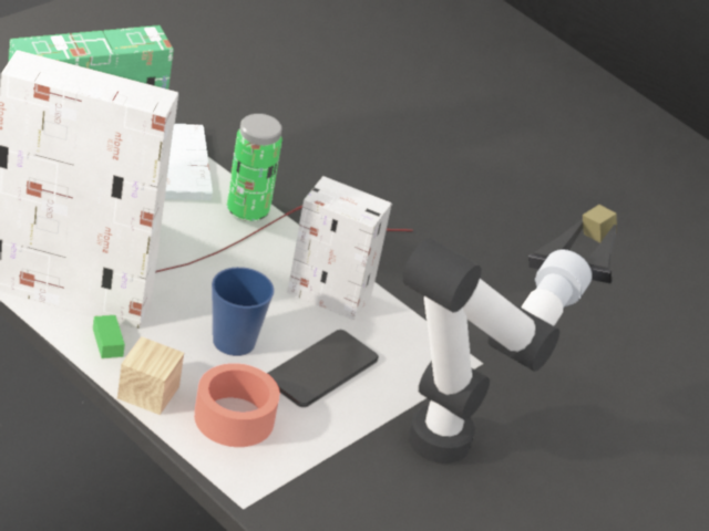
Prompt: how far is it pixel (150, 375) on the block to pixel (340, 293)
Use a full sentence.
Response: The vector from pixel (150, 375) on the block to pixel (340, 293) has a length of 0.33 meters.

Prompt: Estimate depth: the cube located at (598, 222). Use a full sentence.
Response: In camera coordinates, the cube located at (598, 222) has a depth of 2.71 meters.

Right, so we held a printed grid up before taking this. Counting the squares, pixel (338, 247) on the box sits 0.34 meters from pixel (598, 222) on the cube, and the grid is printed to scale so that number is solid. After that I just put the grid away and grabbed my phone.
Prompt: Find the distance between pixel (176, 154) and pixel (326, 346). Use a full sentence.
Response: The straight-line distance between pixel (176, 154) and pixel (326, 346) is 0.43 meters.

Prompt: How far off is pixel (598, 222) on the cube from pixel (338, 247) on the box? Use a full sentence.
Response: Measured in 3D, the distance from pixel (338, 247) on the box to pixel (598, 222) on the cube is 0.34 meters.

